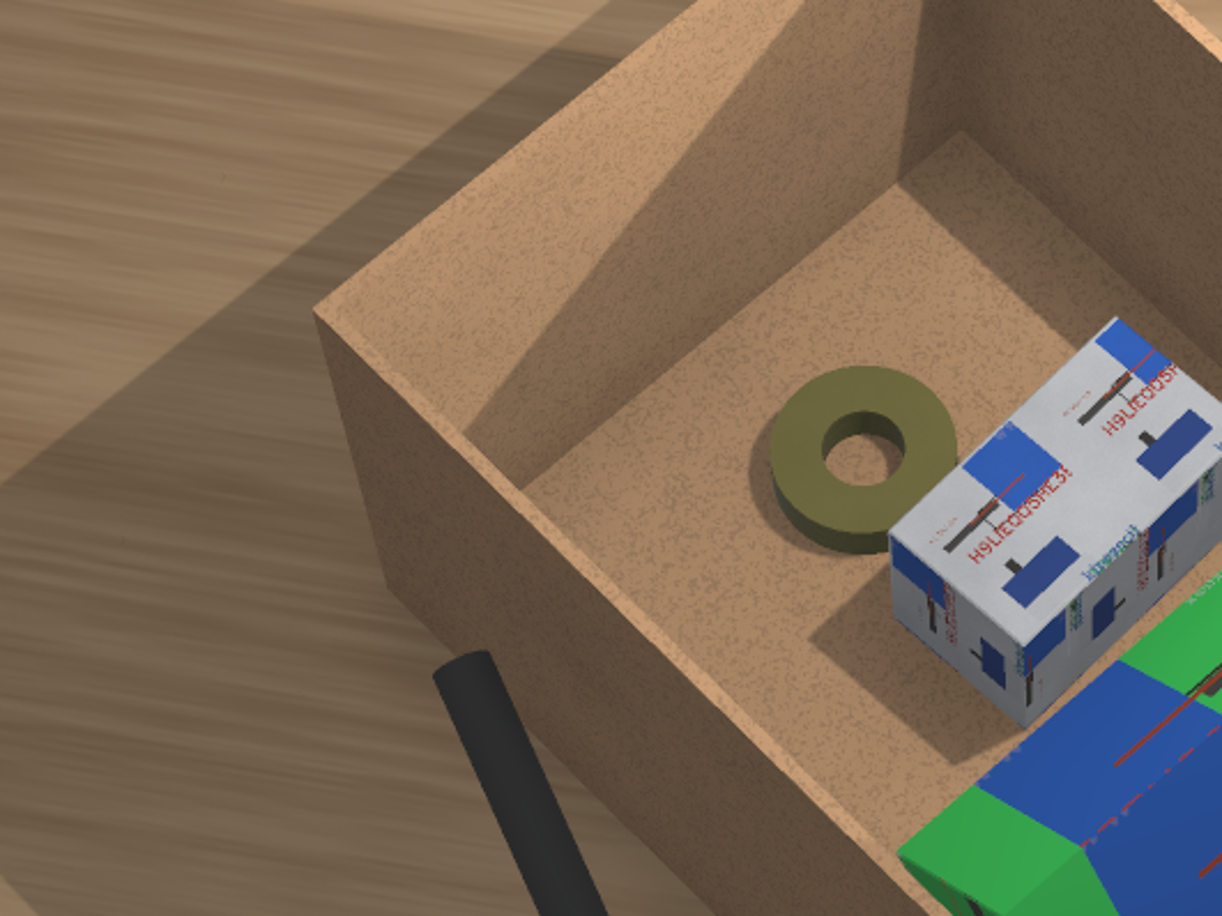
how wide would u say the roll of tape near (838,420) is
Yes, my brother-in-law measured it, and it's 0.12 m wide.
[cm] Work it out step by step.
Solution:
Real size = 12.0 cm (given)
No estimate is needed, so the answer is 12.0 cm.
